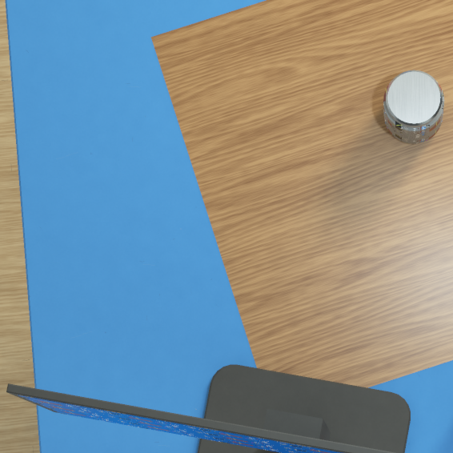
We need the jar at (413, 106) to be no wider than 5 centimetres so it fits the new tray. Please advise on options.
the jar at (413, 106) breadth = 6 centimetres
